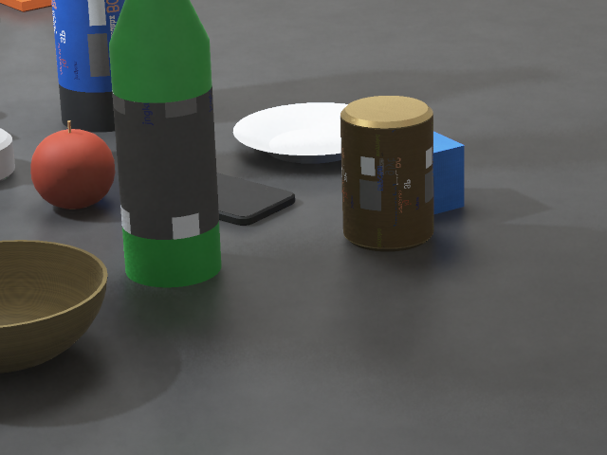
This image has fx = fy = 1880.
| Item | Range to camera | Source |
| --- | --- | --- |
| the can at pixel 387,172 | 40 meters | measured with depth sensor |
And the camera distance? It looks closer to 1.47 meters, so I'd double-check that 40 meters.
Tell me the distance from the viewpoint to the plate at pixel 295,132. About 1.77 meters.
